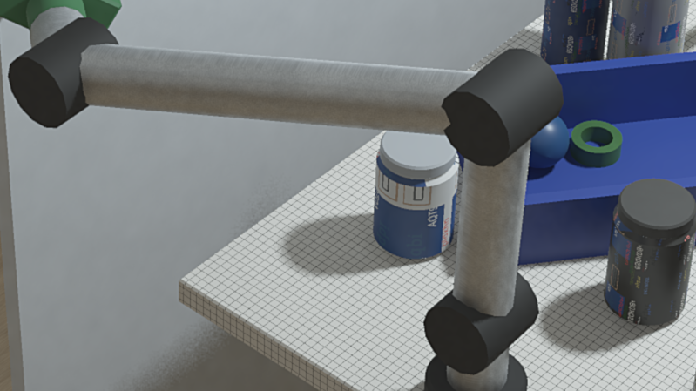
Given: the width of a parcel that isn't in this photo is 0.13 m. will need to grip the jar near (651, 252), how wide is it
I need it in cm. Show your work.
Distance from the camera ≈ 223.1 cm
Edges: (609, 245), (692, 257)
Span in the image = √((692 - 609)² + (257 - 245)²) = 84 px
Focal length ≈ 2490 px
Real span = distance from the camera · span in the image / focal length = 223.1 · 84 / 2490 = 7.5 cm
